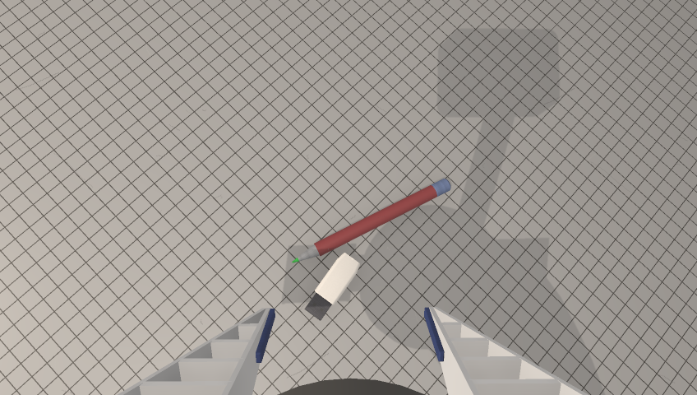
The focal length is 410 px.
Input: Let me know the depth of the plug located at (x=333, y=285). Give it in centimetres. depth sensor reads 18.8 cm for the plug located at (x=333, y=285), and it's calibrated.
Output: 18.8 cm
